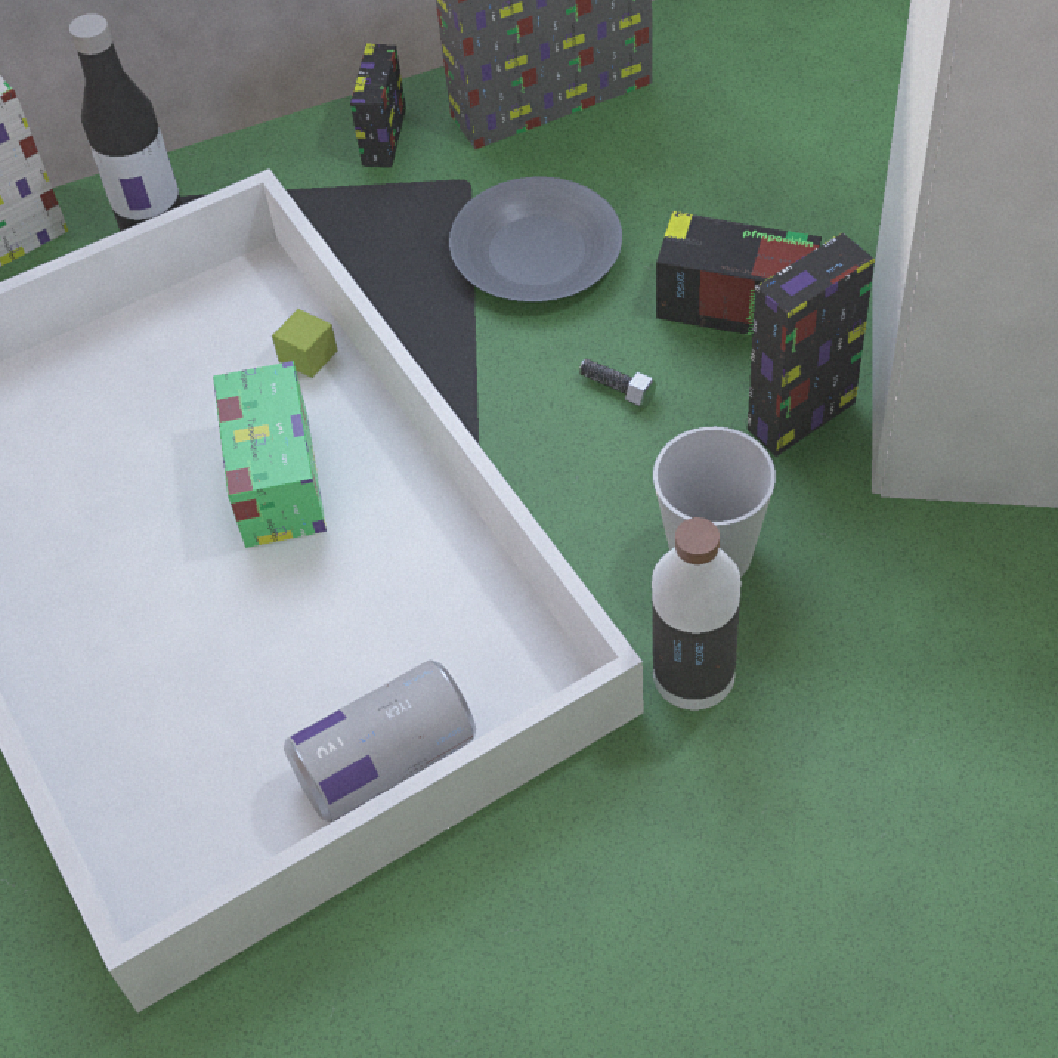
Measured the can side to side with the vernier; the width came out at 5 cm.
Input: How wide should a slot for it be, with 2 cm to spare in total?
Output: 7 cm
